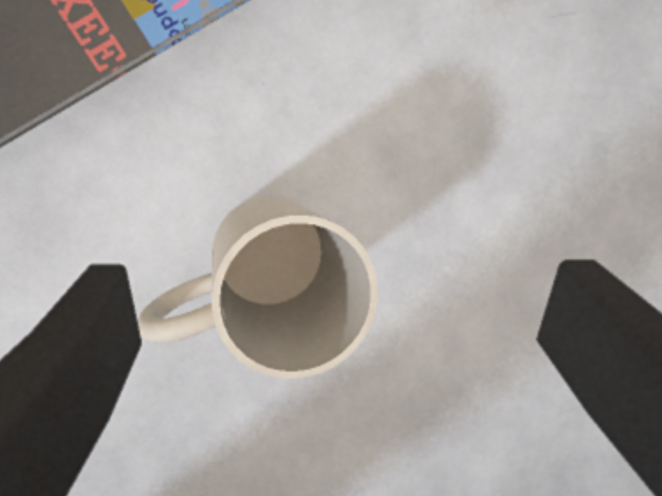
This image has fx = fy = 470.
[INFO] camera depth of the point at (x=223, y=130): 25 cm
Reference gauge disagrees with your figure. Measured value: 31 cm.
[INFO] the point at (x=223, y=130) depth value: 31 cm
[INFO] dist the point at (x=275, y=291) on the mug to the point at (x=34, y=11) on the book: 22.6 cm
